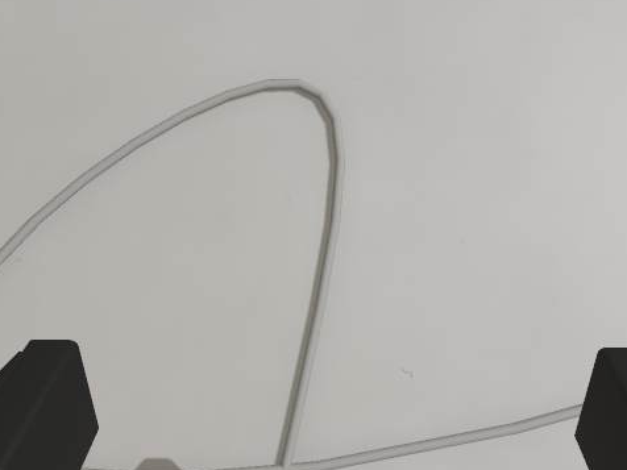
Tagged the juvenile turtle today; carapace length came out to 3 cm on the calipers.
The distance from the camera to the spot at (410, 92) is 19 cm.
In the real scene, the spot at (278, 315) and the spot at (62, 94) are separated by 10 cm, point to point.
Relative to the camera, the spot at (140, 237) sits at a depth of 19 cm.
